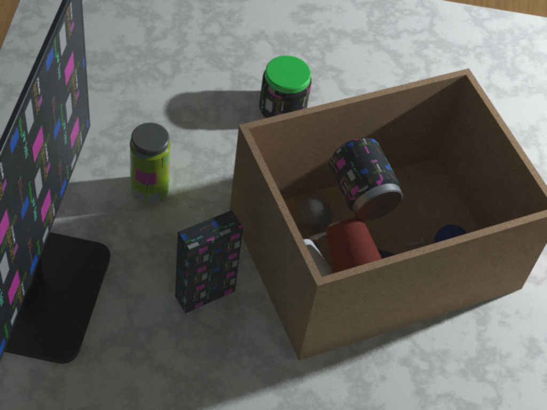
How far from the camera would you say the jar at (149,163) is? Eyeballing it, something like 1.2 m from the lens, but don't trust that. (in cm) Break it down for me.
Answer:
Real span ≈ 6.4 cm
Edge pixels: (130, 163), (170, 163)
Span in the image = 170 - 130 = 40 px
Focal length ≈ 1070 px
Depth = focal length · real span / span in the image = 1070 · 6.4 / 40 = 171.2 cm
